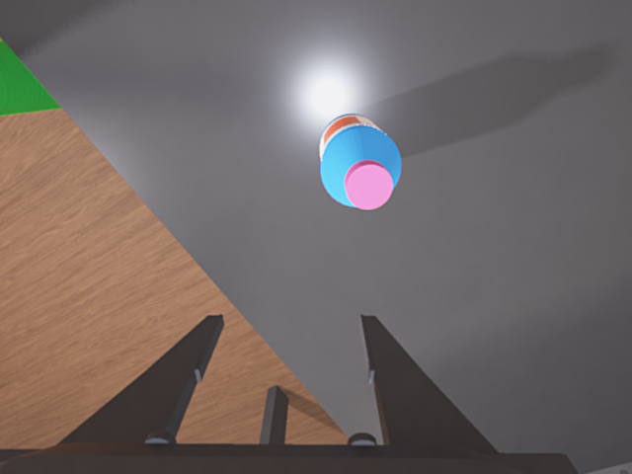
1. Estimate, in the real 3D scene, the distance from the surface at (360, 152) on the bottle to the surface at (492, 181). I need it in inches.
Around 8.5 in
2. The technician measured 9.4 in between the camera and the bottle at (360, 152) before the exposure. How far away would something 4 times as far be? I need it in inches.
37.6 in
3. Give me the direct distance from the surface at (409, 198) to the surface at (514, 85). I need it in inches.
Around 6.4 in
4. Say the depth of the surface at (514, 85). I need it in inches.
Around 13.4 in
